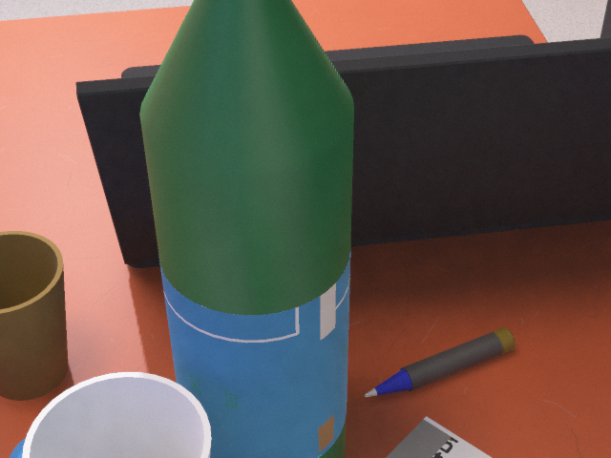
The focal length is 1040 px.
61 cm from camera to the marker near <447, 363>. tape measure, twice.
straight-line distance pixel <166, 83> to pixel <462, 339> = 31 cm.
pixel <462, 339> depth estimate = 64 cm.
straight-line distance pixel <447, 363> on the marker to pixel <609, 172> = 16 cm.
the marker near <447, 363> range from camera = 61 cm.
